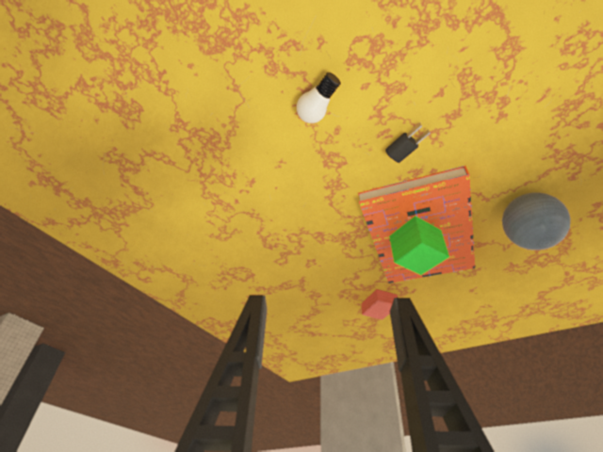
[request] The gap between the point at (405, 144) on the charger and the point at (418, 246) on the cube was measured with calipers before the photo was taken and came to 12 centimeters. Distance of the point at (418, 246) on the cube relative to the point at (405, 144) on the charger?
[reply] 12 centimeters
